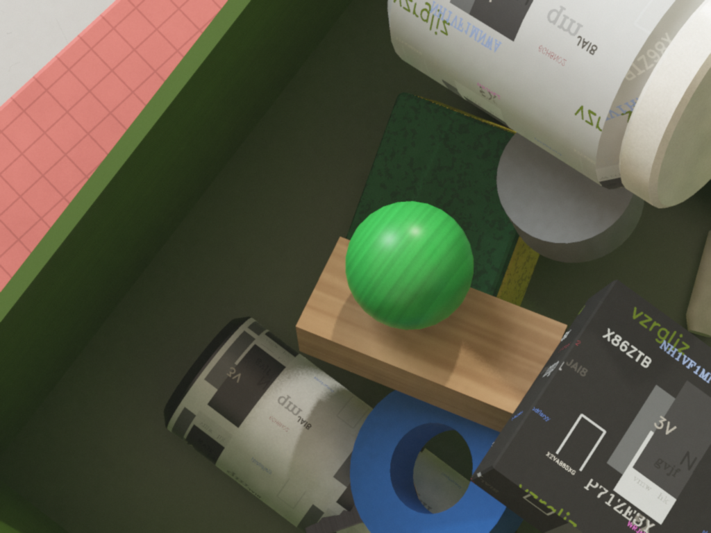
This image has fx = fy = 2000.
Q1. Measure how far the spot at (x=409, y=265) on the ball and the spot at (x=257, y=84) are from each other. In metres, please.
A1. 0.133 metres

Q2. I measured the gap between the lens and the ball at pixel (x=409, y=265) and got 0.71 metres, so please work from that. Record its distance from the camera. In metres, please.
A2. 0.71 metres

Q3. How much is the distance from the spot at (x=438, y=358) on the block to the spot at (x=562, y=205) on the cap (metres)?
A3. 0.076 metres

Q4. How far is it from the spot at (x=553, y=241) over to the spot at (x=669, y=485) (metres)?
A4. 0.107 metres

